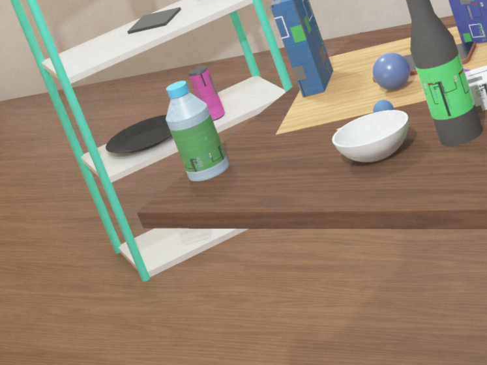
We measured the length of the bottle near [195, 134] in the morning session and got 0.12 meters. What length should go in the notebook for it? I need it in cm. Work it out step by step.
Actual size ≈ 12.0 cm (as stated)
There's nothing to calculate: the length is 12.0 cm.
